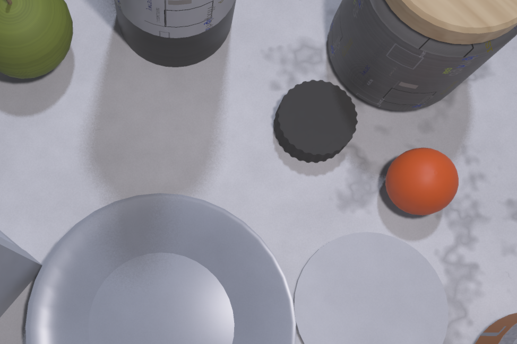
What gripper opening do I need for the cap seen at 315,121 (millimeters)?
~47 mm
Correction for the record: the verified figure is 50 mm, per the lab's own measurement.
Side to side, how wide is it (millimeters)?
50 mm
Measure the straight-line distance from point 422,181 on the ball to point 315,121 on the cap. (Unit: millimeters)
~75 mm
